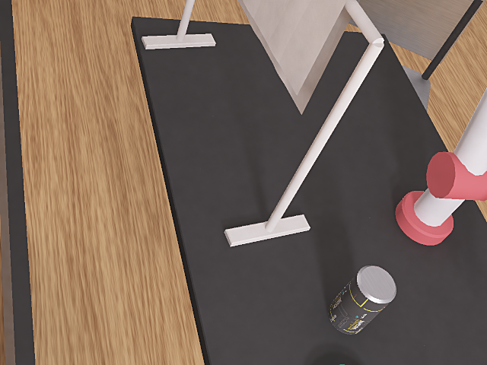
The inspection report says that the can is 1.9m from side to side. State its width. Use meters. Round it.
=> It looks closer to 0.06m, so I'd double-check that 1.9m.
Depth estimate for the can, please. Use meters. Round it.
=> 0.95m
